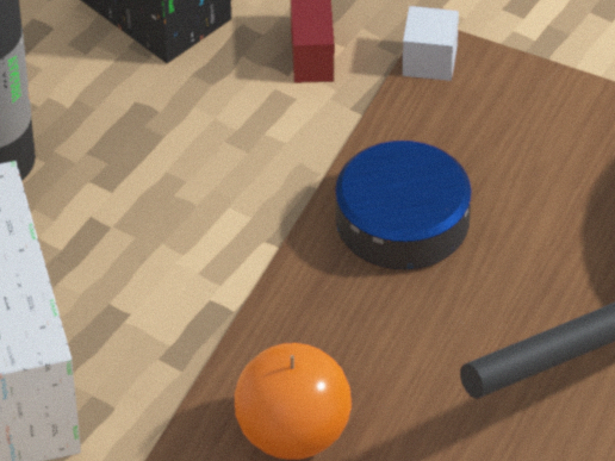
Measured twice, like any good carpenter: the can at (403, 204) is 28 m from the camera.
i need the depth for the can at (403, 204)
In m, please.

About 1.93 m, going by the photo. Is 28 m a typo?

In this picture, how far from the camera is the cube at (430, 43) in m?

2.02 m

